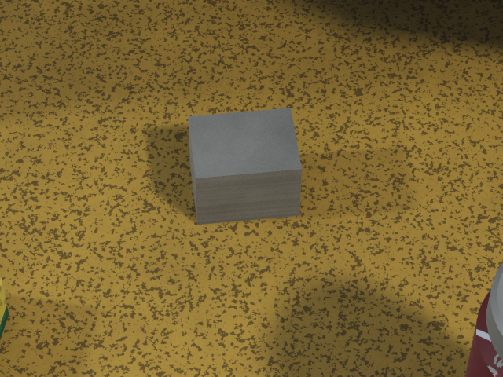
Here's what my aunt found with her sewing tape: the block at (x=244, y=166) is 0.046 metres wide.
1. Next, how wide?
0.046 metres.
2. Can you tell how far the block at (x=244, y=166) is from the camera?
0.661 metres.
